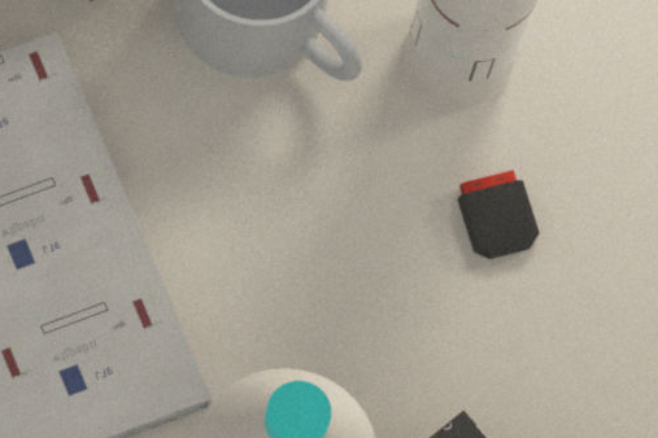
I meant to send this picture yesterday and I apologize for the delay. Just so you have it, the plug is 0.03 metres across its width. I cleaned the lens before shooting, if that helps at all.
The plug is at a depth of 1.94 metres.
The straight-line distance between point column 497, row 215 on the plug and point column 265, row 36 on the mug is 0.13 metres.
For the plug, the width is 0.03 metres.
